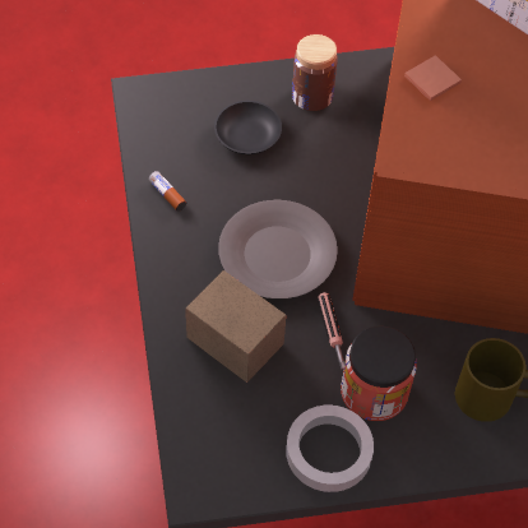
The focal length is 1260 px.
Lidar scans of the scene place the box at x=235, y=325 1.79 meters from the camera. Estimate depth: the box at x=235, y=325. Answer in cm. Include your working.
Distance ≈ 179.0 cm, as given
No estimate is needed, so the answer is 179.0 cm.
